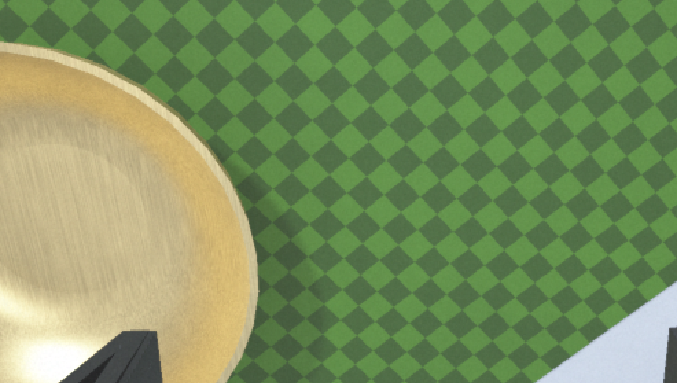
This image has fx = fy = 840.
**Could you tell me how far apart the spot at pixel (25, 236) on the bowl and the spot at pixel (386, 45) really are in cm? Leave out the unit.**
16.1

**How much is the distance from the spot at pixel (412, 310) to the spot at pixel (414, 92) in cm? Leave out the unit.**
9.6

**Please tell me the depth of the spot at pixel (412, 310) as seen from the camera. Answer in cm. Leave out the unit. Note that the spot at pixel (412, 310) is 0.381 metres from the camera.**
38.1

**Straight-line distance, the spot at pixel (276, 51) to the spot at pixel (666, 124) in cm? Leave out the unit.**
16.4

